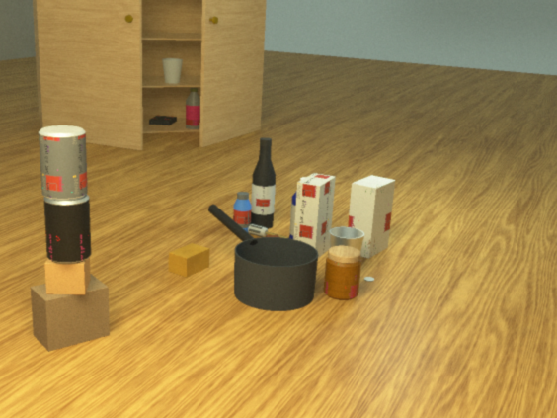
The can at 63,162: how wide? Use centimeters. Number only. 7.1
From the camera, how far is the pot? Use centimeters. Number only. 142.6
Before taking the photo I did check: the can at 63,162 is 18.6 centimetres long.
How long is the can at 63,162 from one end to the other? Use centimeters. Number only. 18.6
